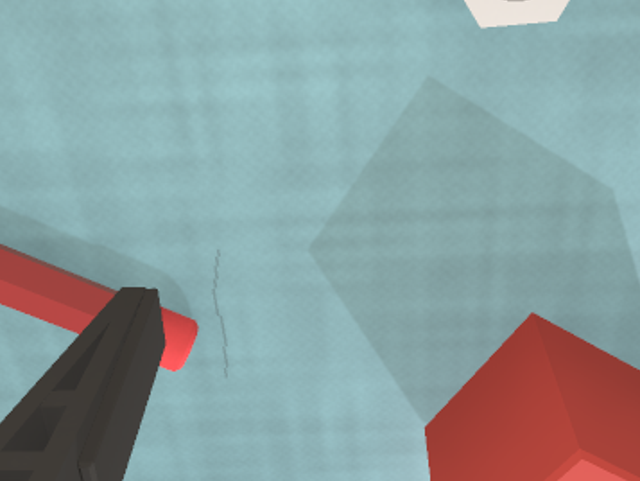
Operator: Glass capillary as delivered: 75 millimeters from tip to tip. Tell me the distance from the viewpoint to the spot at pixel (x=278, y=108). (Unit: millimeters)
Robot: 126
